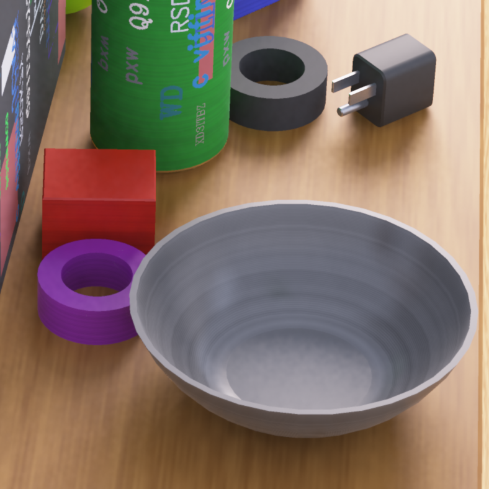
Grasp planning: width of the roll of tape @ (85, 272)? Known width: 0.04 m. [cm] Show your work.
True size ~ 4.0 cm (from the question)
No estimate is needed, so the answer is 4.0 cm.
